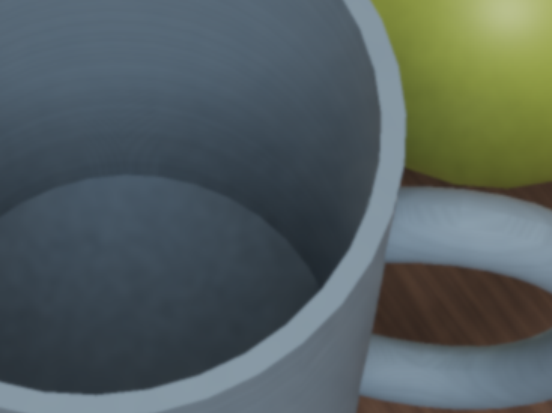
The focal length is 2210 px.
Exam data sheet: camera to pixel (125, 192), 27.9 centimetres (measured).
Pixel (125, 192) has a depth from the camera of 27.9 centimetres.
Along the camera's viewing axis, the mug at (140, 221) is 27.8 centimetres out.
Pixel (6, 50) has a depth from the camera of 24 centimetres.
